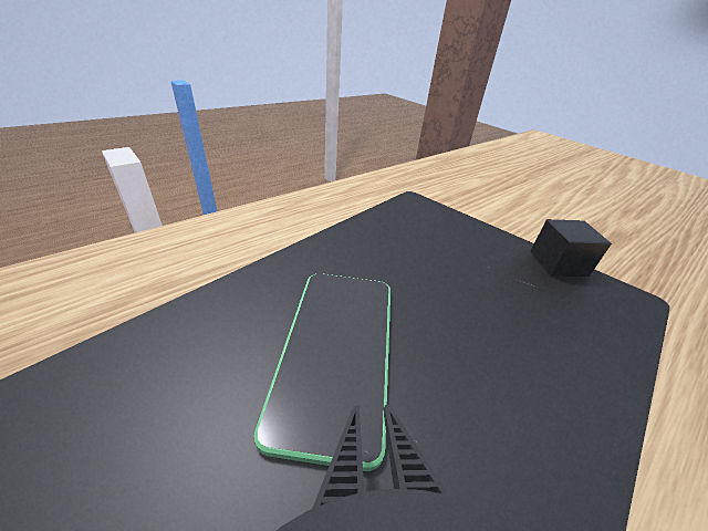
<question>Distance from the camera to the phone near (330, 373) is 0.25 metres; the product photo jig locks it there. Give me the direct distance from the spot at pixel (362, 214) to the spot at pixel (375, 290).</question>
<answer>0.17 metres</answer>
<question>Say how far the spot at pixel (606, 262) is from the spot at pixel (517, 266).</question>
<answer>0.13 metres</answer>
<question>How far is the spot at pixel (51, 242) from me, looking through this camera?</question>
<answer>2.11 metres</answer>
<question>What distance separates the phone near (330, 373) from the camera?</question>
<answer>0.25 metres</answer>
